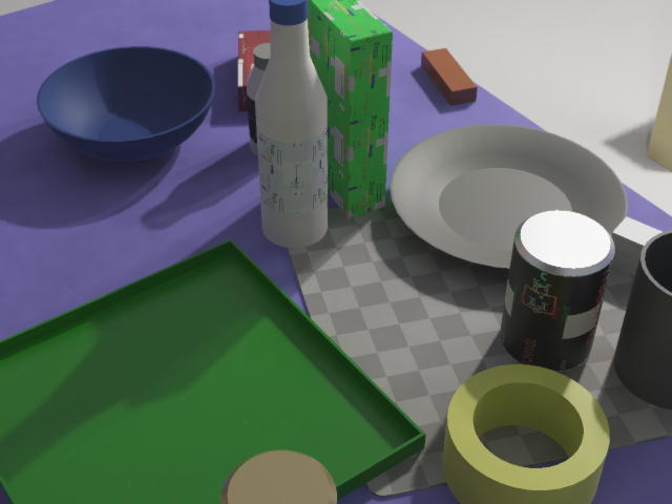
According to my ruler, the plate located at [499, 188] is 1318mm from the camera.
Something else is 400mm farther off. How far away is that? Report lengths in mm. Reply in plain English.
That comes to 1718mm.
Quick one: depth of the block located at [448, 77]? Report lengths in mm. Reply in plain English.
The distance from the camera to the block located at [448, 77] is 1491mm.
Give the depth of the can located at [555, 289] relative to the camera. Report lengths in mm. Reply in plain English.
The camera depth at the can located at [555, 289] is 1004mm.
